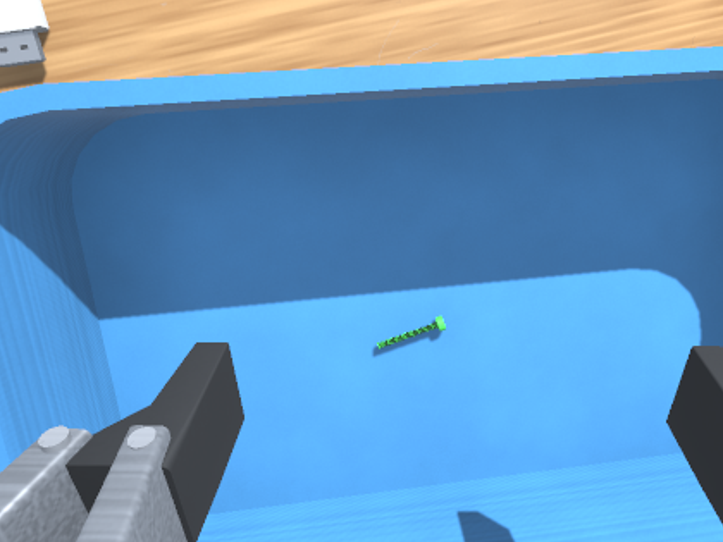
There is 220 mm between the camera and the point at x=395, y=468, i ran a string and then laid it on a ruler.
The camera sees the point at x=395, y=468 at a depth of 220 mm.
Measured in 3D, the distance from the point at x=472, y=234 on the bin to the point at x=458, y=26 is 73 mm.
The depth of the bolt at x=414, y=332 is 199 mm.
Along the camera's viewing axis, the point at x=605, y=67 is 123 mm out.
